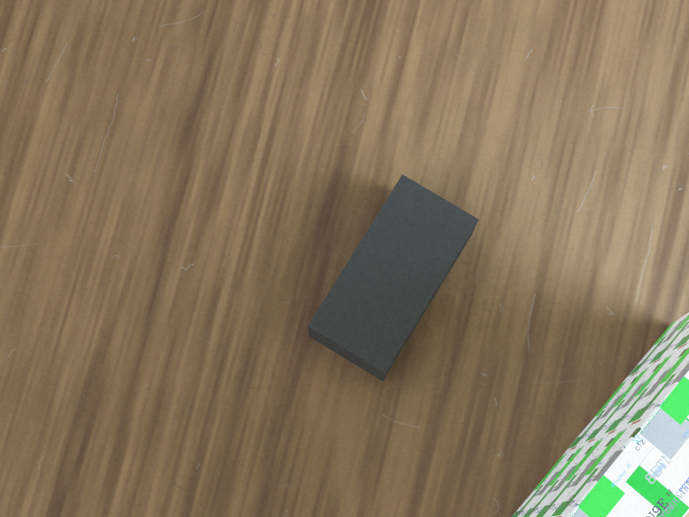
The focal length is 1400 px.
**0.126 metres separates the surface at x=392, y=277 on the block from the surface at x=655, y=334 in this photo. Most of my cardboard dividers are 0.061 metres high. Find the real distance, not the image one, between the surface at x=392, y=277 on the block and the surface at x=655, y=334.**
0.126 metres

